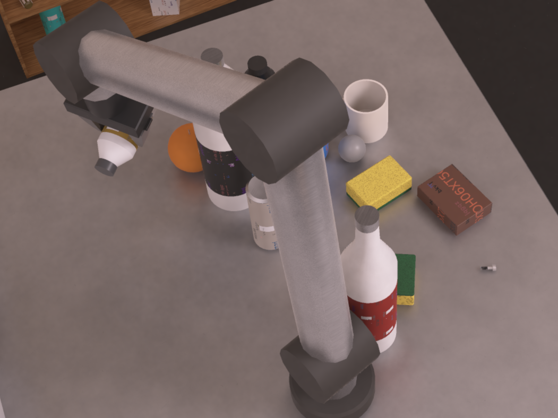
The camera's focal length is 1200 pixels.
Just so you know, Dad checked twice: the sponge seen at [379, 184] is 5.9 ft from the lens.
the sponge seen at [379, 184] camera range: 5.9 ft
